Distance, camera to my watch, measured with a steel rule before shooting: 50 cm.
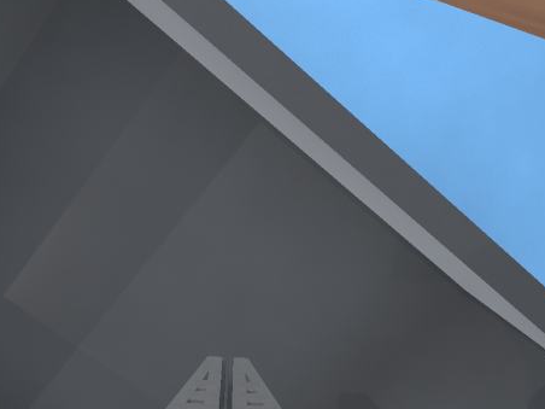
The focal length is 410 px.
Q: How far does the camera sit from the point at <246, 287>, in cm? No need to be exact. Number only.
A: 15
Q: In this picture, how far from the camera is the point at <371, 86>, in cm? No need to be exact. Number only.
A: 14
